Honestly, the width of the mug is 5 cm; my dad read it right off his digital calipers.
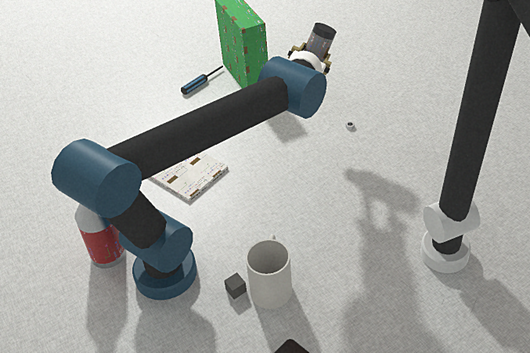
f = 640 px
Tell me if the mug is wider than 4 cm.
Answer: Yes
